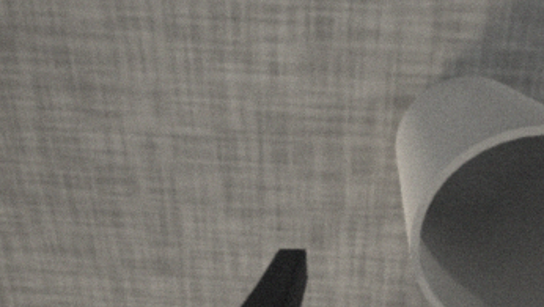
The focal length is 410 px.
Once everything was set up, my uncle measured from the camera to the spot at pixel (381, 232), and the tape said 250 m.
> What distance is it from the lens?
It looks closer to 253 mm, so I'd double-check that 250 m.
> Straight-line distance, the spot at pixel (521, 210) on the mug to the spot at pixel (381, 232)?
around 87 mm
